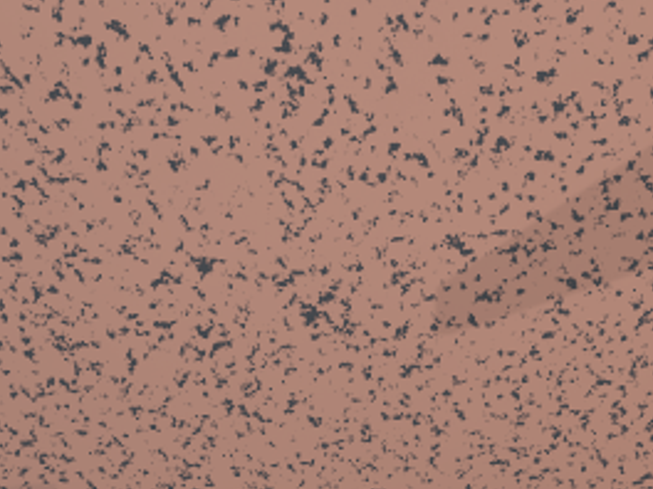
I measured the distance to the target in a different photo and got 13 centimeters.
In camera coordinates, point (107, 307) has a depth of 18 centimeters.
